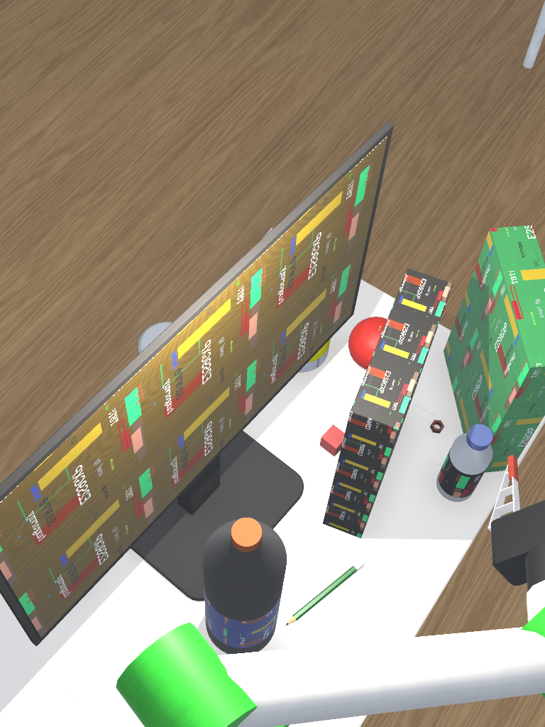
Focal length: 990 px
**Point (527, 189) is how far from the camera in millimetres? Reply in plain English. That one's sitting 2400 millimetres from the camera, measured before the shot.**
The z-distance from the camera to point (527, 189) is 2400 millimetres.

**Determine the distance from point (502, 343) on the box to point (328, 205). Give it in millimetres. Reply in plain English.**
The Euclidean distance from point (502, 343) on the box to point (328, 205) measures 311 millimetres.

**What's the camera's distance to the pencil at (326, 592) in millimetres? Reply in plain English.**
The camera depth at the pencil at (326, 592) is 1196 millimetres.

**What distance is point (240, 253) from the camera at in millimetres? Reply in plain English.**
Along the camera's viewing axis, point (240, 253) is 2265 millimetres out.

